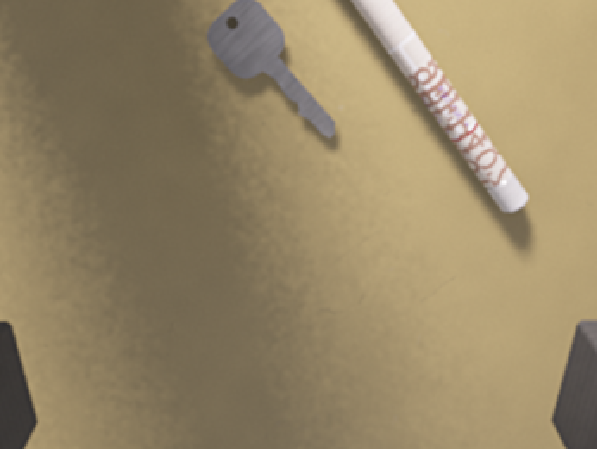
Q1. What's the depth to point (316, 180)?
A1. 21.7 centimetres

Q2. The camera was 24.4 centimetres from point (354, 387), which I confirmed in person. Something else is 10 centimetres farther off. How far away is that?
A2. 34.4 centimetres

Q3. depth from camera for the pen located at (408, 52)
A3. 19.8 centimetres

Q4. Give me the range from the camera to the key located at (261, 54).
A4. 20 centimetres

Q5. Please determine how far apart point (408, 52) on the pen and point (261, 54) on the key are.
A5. 4.9 centimetres

